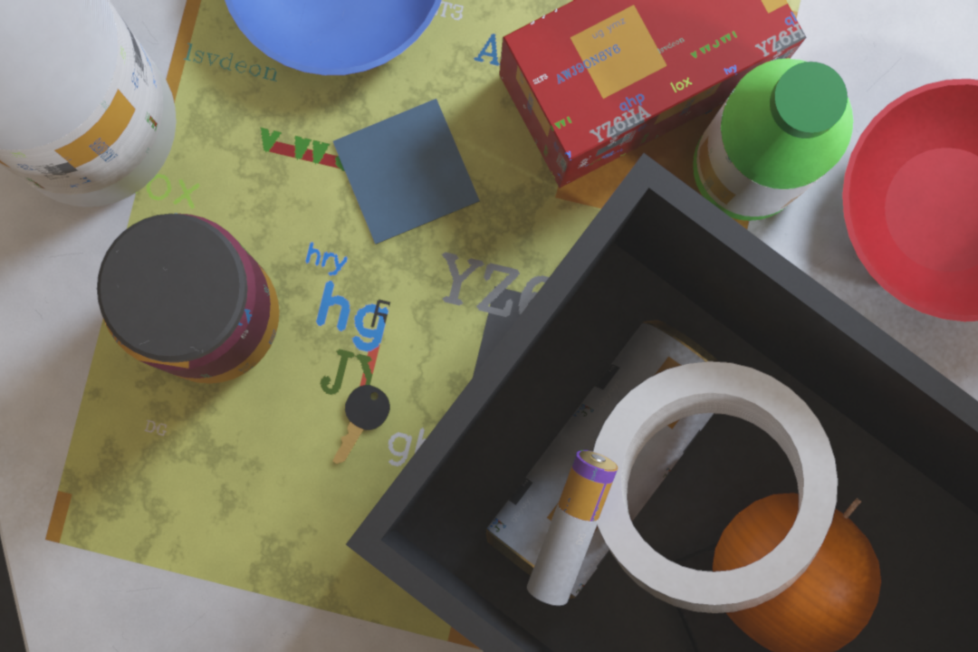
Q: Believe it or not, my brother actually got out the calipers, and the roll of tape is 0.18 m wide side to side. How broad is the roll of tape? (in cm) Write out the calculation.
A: Physical size ≈ 18.0 cm (as stated)
Answer: 18.0 cm
